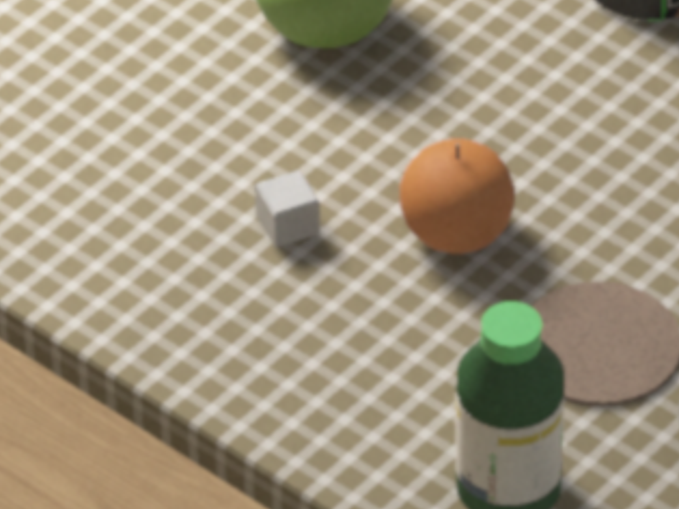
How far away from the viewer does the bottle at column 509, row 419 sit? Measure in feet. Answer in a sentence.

Its depth is about 9.5 feet.

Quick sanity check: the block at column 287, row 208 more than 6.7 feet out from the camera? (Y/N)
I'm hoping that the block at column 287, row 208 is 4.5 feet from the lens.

Y

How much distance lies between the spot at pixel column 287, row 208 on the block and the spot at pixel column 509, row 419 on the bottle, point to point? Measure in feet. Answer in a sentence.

I'd say 0.8 feet.

